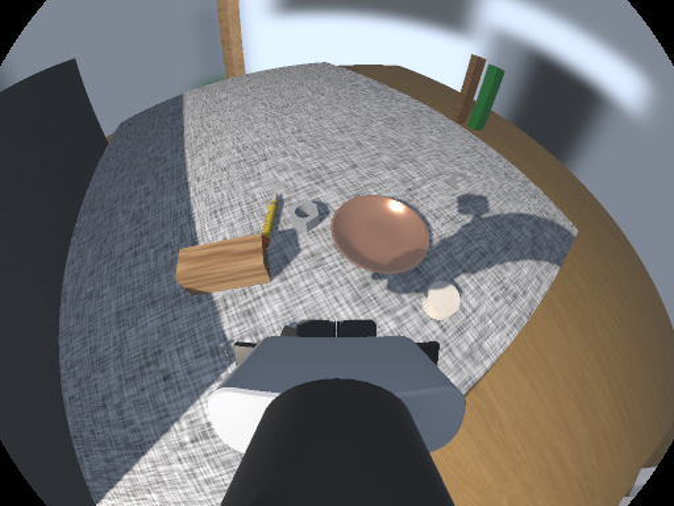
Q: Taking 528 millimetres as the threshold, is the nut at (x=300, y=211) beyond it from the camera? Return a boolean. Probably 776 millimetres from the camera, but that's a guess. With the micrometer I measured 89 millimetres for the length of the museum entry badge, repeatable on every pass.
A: false
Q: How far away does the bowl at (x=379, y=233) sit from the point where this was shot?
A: 330 millimetres
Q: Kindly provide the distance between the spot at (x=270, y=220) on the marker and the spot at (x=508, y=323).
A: 364 millimetres
